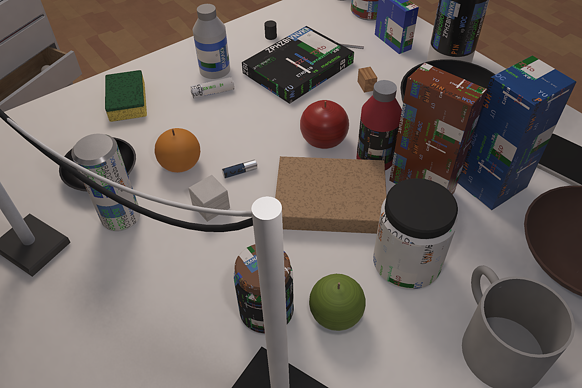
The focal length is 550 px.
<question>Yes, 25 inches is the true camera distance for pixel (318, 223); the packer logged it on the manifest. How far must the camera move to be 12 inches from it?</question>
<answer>13 inches</answer>
